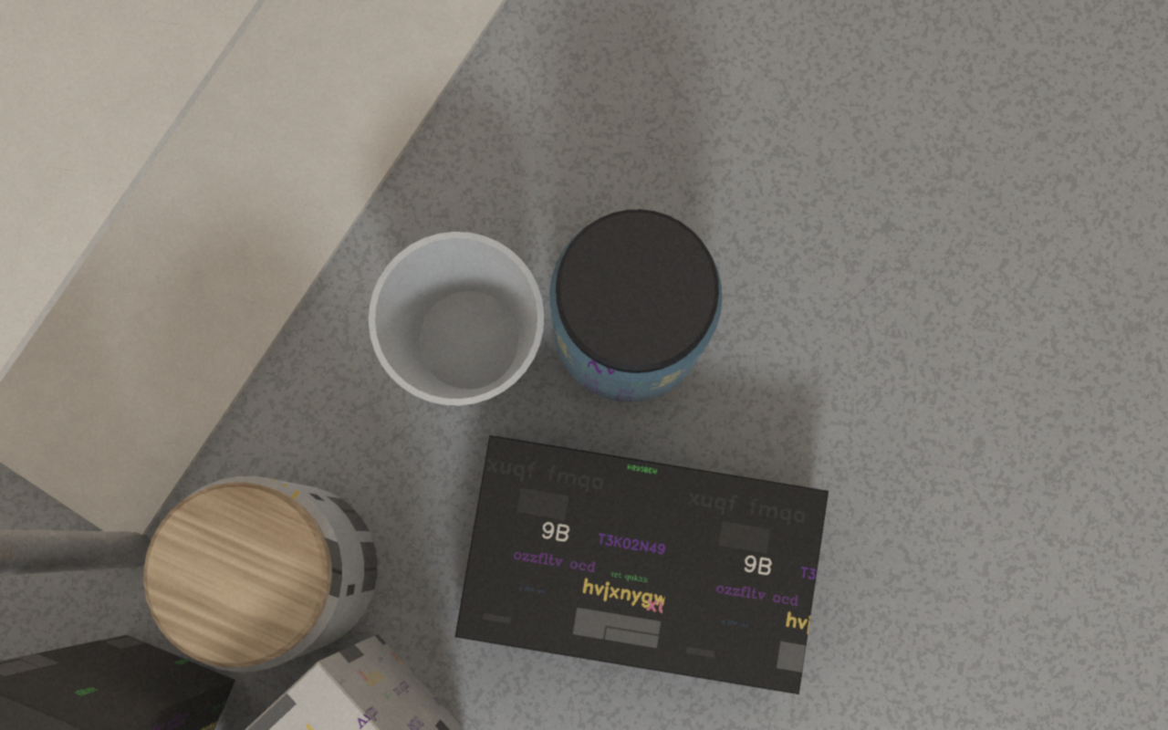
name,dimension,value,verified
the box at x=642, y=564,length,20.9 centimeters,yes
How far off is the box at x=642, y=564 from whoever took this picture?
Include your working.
Actual size ≈ 20.9 cm (your figure)
Endpoints: (472, 535), (813, 592)
Size in pixels = √((813 - 472)² + (592 - 535)²) = 346 px
Focal length ≈ 1530 px
Depth = focal length × actual size / size in pixels = 1530 × 20.9 / 346 = 92.4 cm
